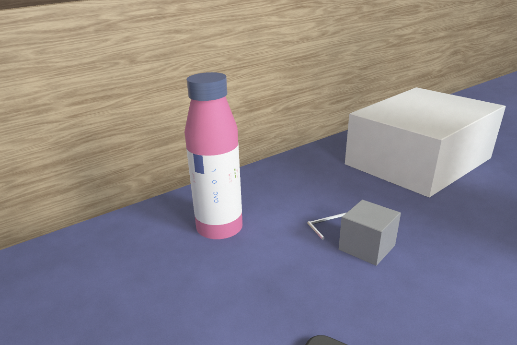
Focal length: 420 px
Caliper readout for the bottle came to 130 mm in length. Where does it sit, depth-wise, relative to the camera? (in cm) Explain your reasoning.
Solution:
Real span = 13.0 cm, as given
Edge pixels: (207, 72), (217, 239)
Apparent span = √((217 - 207)² + (239 - 72)²) = 167 px
Distance = focal length × real span / apparent span = 420 × 13.0 / 167 = 32.7 cm
